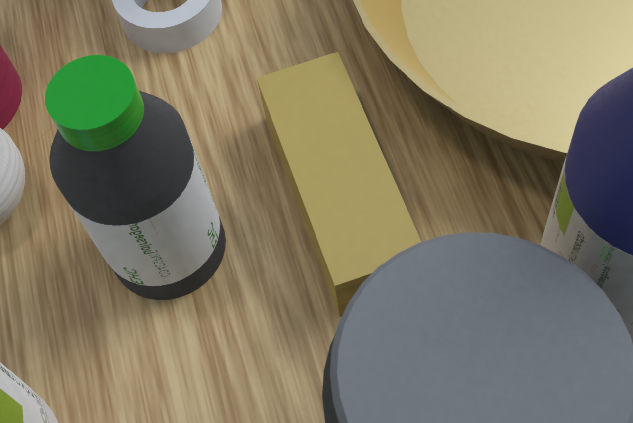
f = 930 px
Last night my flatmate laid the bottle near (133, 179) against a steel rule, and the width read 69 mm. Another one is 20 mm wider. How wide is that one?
89 mm.
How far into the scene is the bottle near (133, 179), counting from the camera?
Around 446 mm.
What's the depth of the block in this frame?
Around 532 mm.
